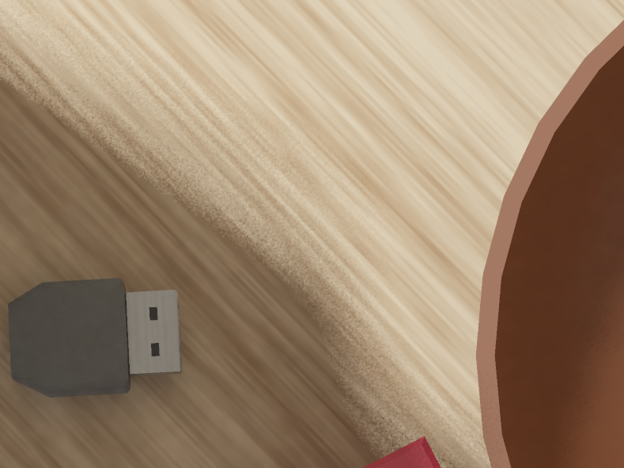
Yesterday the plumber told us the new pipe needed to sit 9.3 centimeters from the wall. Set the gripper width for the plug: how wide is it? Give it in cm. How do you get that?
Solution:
Depth ≈ 64.7 cm
Edge pixels: (91, 280), (98, 394)
Size in pixels = sqrt((98 - 91)^2 + (394 - 280)^2) = 114 px
Focal length ≈ 3840 px
Physical size = depth * size in pixels / focal length = 64.7 * 114 / 3840 = 1.9 cm
